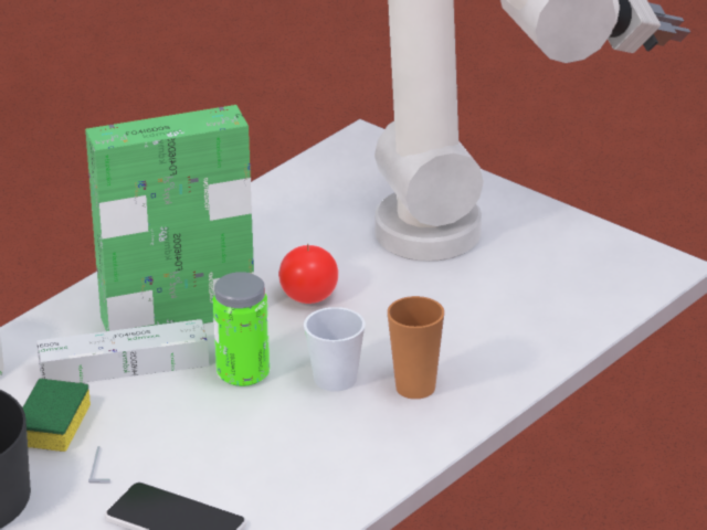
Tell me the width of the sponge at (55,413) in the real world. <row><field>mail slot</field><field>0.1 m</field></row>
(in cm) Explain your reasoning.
Distance ≈ 284.7 cm
Opposite edges: (25, 411), (82, 418)
Apparent size = √((82 − 25)² + (418 − 411)²) = 57 px
Focal length ≈ 2490 px
Real size = distance × apparent size / focal length = 284.7 × 57 / 2490 = 6.5 cm
